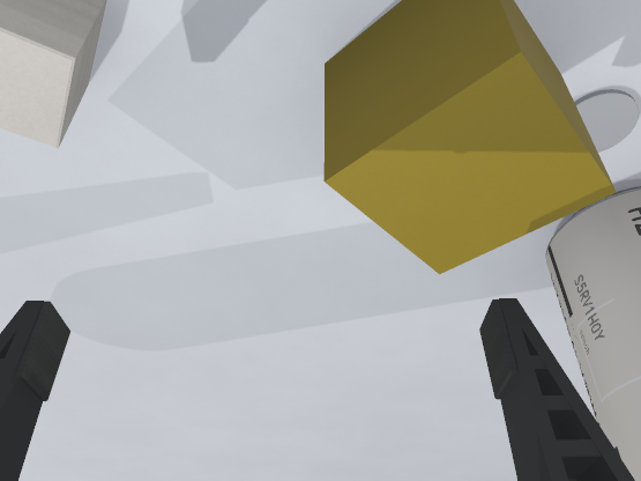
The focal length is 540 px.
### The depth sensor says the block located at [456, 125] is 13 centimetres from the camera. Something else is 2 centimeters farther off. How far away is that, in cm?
15

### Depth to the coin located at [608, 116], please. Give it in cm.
19.3

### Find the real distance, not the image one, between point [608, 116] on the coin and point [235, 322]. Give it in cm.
21.1

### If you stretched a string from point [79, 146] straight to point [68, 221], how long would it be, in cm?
4.8

